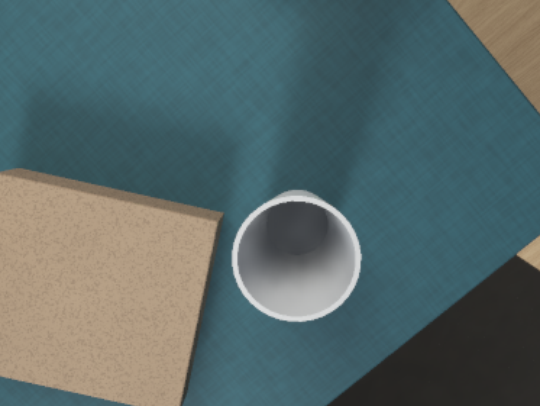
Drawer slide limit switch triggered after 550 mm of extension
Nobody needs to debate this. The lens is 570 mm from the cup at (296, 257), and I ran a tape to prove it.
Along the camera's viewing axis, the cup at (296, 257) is 570 mm out.
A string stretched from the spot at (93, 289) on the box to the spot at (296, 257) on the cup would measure 206 mm.
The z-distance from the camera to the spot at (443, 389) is 1287 mm.
